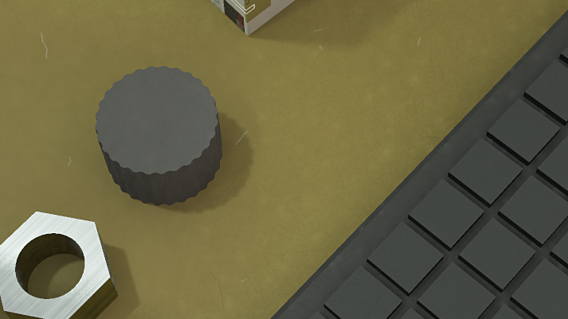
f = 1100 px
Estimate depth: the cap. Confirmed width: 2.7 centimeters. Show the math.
Real size ≈ 2.7 cm (from the question)
Endpoints: (101, 149), (218, 122)
Size in pixels = √((218 - 101)² + (149 - 122)²) = 120 px
Distance from the camera = focal length × real size / size in pixels = 1100 × 2.7 / 120 = 24.8 cm
